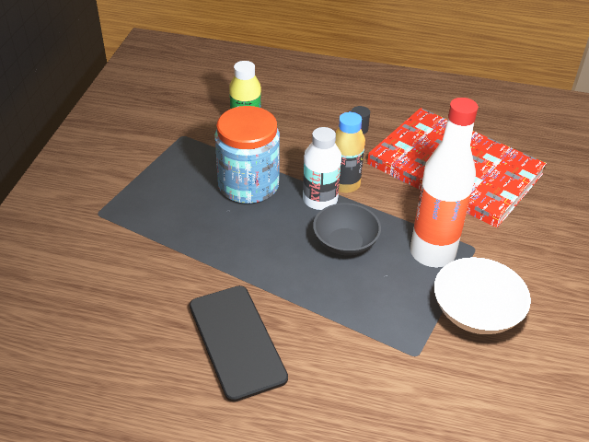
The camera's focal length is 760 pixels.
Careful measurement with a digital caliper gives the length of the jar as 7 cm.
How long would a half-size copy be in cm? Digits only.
3.5
